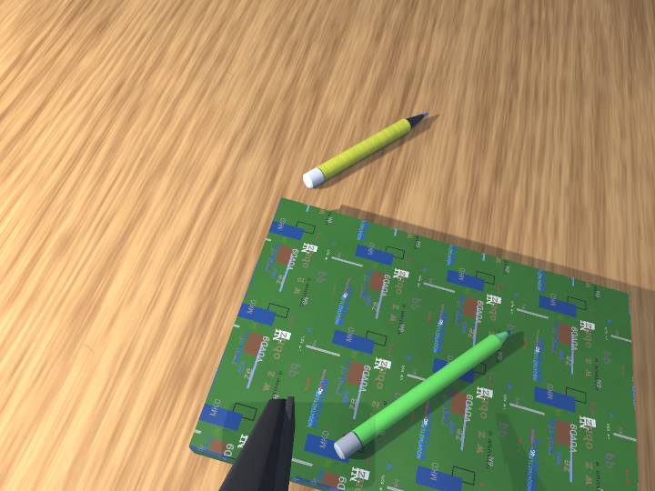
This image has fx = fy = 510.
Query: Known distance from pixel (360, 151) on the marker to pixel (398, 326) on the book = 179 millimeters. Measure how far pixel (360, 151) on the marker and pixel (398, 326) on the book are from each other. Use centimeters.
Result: 17.9 cm.
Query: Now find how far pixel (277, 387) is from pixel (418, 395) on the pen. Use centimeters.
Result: 9.4 cm.
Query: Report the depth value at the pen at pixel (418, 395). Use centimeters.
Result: 33.7 cm.
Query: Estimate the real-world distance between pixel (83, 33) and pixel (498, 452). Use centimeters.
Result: 54.5 cm.
